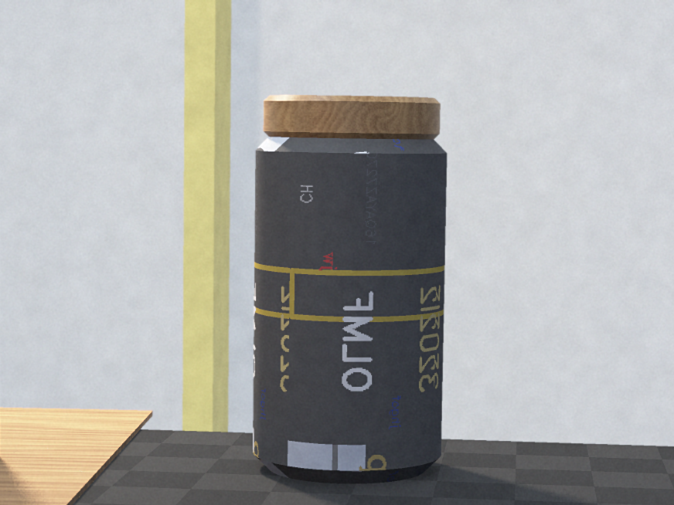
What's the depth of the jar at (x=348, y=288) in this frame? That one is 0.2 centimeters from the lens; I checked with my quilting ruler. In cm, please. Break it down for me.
0.2 centimeters can't be right, so I'll go by the picture.
Physical size ≈ 13.8 cm
Edges: (345, 483), (352, 96)
Size in pixels = √((352 − 345)² + (483 − 96)²) = 387 px
Focal length ≈ 1750 px
Distance = focal length × physical size ÷ size in pixels = 1750 × 13.8 ÷ 387 = 62.4 cm
